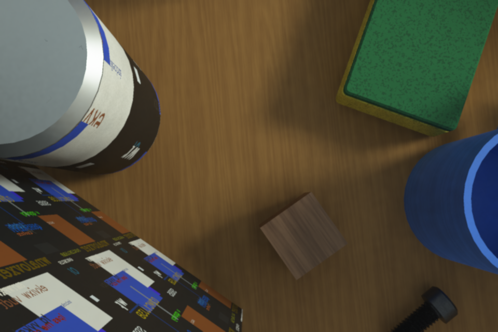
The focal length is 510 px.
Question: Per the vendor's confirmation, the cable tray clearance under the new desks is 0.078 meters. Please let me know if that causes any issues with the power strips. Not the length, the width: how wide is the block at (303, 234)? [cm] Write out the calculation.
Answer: Depth ≈ 25.5 cm
Endpoints: (277, 252), (328, 216)
Size in the image = √((328 - 277)² + (252 - 216)²) = 62 px
Real size = depth × size in the image / focal length = 25.5 × 62 / 510 = 3.1 cm
